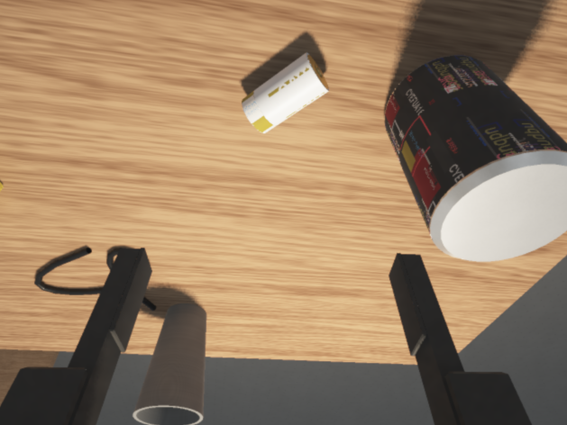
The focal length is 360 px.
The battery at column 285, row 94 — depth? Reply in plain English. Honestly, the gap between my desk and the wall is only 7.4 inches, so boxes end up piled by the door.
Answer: Roughly 8.5 inches.
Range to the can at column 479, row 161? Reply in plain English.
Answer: 6.3 inches.
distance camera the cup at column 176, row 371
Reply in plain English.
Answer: 14.1 inches, roughly.
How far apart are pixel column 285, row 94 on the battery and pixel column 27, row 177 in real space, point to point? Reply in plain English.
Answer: Looks like 8.6 inches.
